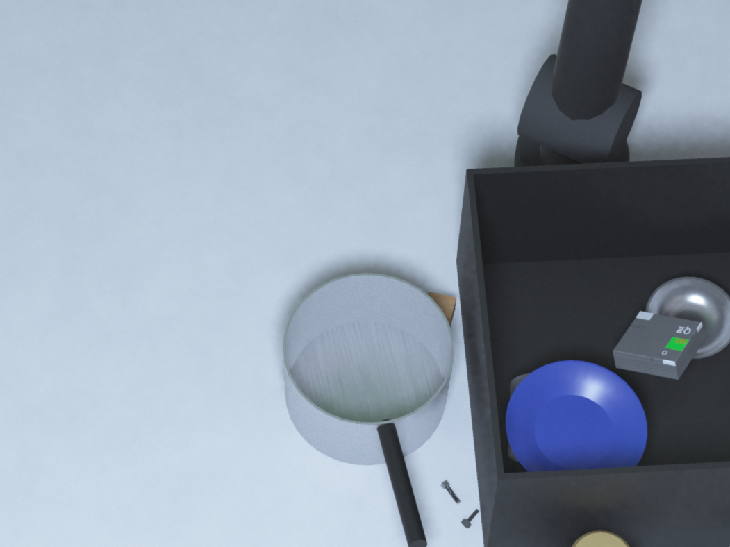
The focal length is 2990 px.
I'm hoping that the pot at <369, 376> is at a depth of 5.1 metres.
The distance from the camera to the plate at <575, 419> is 3.5 metres.
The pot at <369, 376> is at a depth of 3.6 metres.
